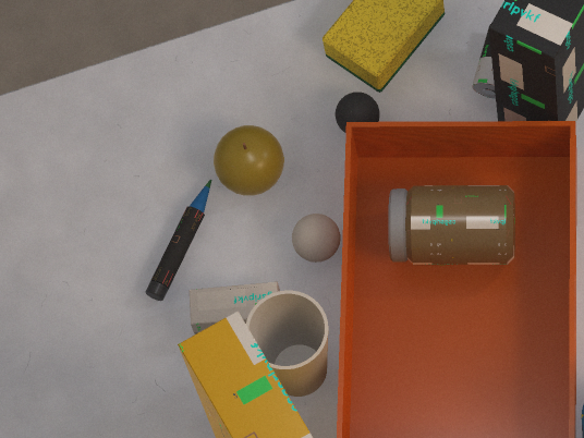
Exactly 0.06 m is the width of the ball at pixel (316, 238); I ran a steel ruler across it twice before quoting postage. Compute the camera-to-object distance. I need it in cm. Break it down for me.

Real span ≈ 6.0 cm, as given
Edges: (292, 238), (340, 238)
Apparent span = 340 - 292 = 48 px
Focal length ≈ 3240 px
Depth = focal length * real span / apparent span = 3240 * 6.0 / 48 = 405.0 cm
